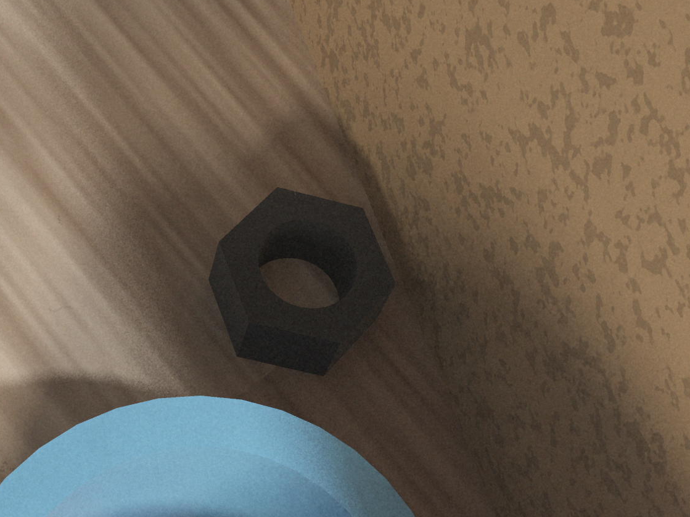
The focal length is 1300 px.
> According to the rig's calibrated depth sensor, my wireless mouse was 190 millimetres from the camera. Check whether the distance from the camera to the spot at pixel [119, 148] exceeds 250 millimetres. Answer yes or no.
Yes.
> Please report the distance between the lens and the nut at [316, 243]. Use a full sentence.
The depth of the nut at [316, 243] is 332 millimetres.
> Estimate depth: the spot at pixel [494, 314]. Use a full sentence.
The camera depth at the spot at pixel [494, 314] is 296 millimetres.
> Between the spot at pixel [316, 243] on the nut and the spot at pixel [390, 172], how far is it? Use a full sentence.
Measured point to point, the spot at pixel [316, 243] on the nut and the spot at pixel [390, 172] are 27 millimetres apart.
